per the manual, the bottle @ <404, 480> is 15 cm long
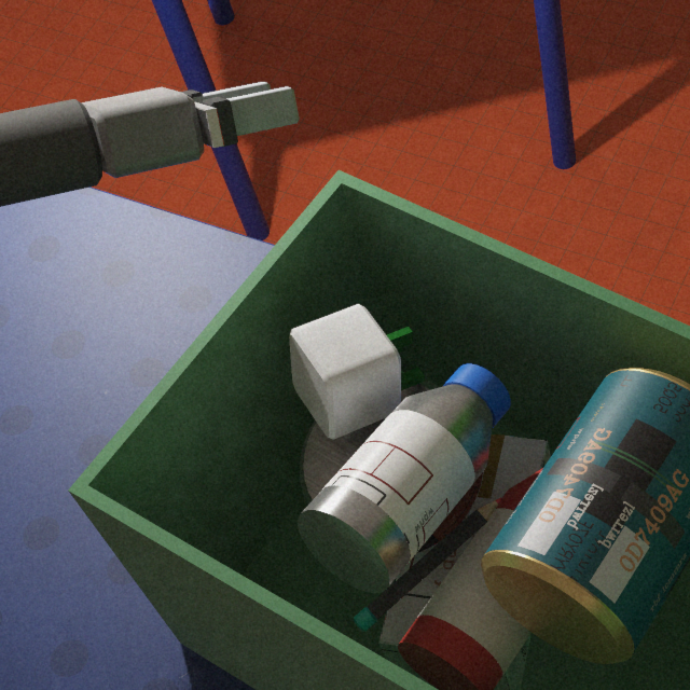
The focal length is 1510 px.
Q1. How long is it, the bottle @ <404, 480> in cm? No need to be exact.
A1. 15 cm

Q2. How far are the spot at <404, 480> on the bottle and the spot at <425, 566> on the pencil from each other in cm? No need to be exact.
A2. about 8 cm

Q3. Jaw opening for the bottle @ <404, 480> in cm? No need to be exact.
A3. about 6 cm

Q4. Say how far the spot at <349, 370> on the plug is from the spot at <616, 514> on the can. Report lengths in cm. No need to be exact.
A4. about 19 cm

